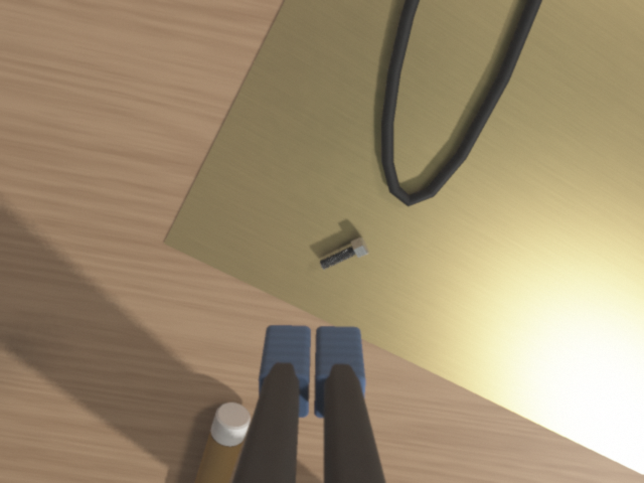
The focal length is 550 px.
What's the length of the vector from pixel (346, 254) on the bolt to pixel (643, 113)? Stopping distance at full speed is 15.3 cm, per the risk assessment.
Roughly 13.2 cm in a straight line.
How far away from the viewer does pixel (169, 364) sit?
Estimated at 27.9 cm.
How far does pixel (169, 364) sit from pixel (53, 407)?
Around 7.2 cm, point to point.
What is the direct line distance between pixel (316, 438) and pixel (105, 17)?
22.9 cm
